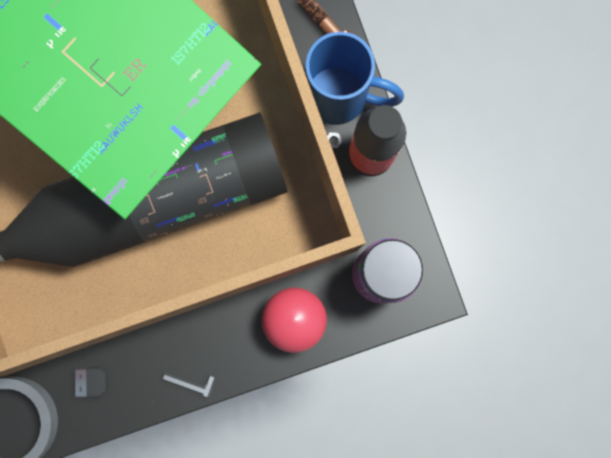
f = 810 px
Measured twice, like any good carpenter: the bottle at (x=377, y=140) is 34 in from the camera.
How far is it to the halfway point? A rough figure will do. That would be 17 in.
